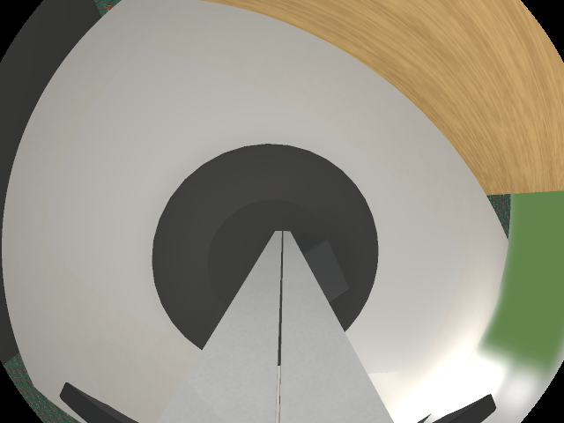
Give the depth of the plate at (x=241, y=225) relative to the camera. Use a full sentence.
The plate at (x=241, y=225) has a depth from the camera of 16.1 cm.

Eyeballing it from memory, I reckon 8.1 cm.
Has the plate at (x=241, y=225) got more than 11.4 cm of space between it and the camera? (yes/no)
yes

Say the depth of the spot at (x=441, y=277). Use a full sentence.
The distance between the lens and the spot at (x=441, y=277) is 24.5 cm.

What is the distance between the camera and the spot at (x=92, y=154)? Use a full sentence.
The spot at (x=92, y=154) is at a depth of 12.5 cm.

